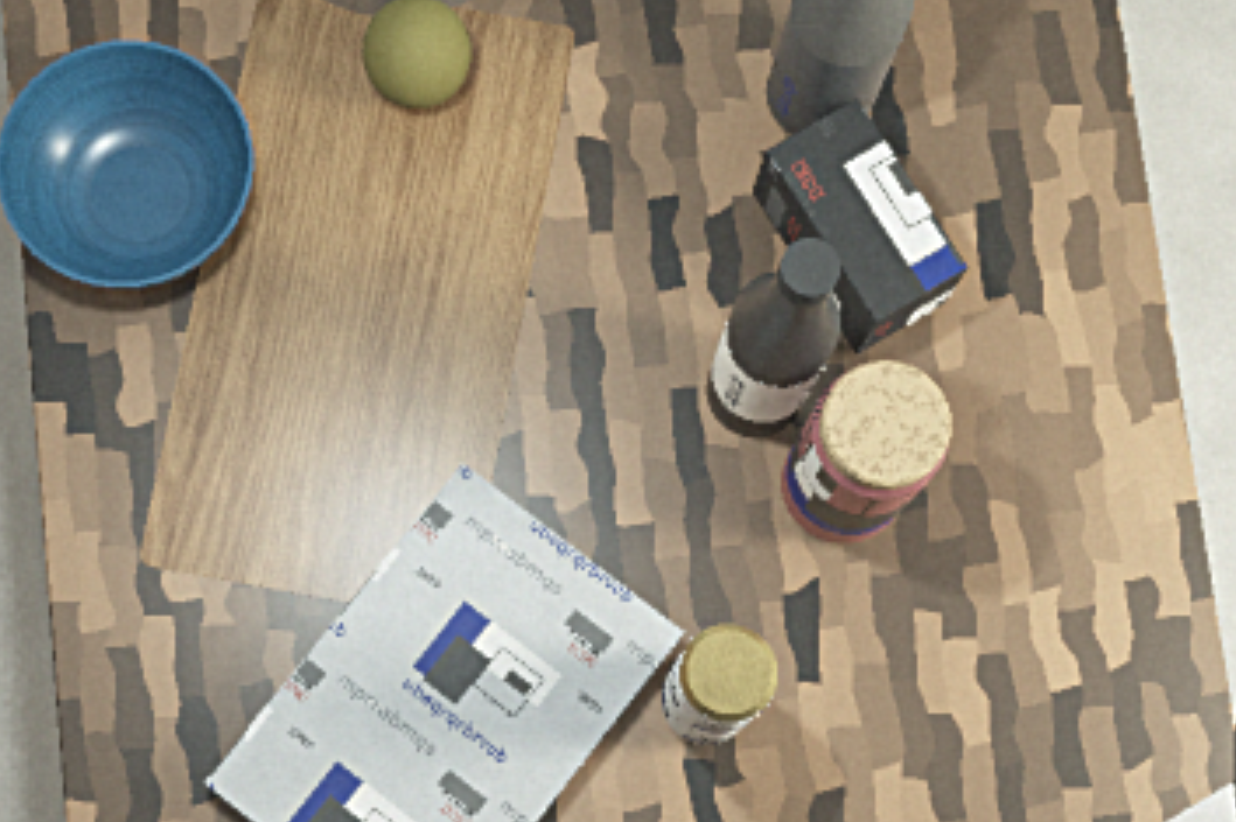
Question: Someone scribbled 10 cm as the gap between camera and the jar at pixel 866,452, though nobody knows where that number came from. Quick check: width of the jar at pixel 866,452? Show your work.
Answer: Depth: about 107.9 cm
Edge pixels: (818, 404), (912, 498)
Apparent size = sqrt((912 - 818)^2 + (498 - 404)^2) = 133 px
Focal length: about 2010 px
Physical size = depth * apparent size / focal length = 107.9 * 133 / 2010 = 7.1 cm
